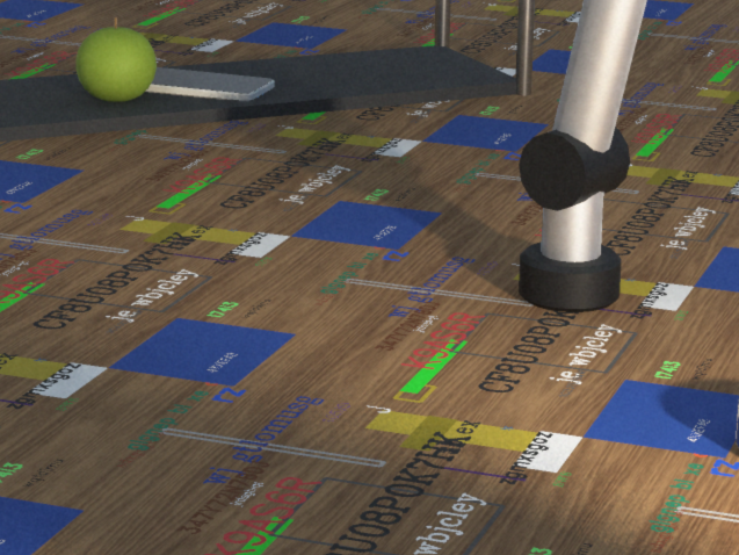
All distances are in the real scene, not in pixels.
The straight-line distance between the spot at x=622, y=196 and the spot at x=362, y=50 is 0.61 m.
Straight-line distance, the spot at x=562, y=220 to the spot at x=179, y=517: 0.47 m.
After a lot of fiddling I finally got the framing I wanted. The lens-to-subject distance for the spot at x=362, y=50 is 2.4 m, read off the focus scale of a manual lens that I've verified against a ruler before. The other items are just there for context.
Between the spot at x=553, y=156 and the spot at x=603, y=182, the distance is 0.04 m.
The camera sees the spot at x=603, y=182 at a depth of 1.6 m.
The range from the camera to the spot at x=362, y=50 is 2.4 m.
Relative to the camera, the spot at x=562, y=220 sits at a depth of 1.6 m.
